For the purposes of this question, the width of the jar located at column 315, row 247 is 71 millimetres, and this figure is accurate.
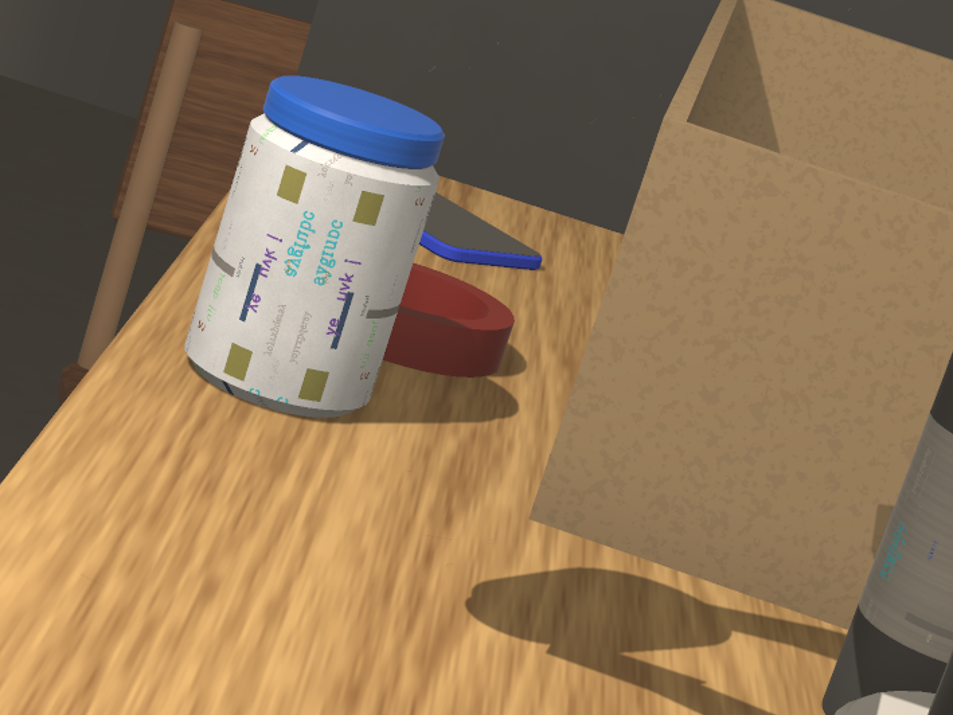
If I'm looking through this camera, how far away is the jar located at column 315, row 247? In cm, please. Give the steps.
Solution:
Real span ≈ 7.1 cm (given)
Edges: (222, 221), (407, 276)
Span in the image = √((407 − 222)² + (276 − 221)²) = 193 px
Focal length ≈ 2510 px
Distance from the camera = focal length × real span ÷ span in the image = 2510 × 7.1 ÷ 193 = 92.3 cm
